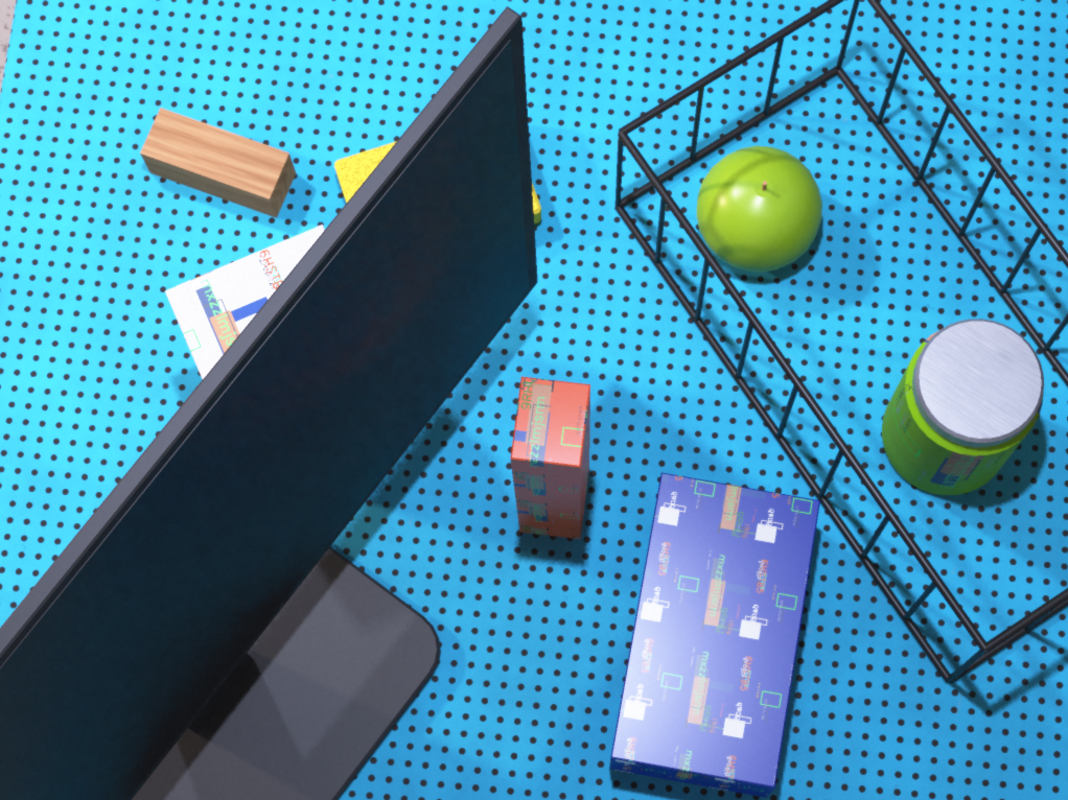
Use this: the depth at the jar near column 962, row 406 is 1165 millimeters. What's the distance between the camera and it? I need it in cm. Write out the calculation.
Depth ≈ 116.5 cm (your figure)
There's nothing to calculate: the depth is 116.5 cm.
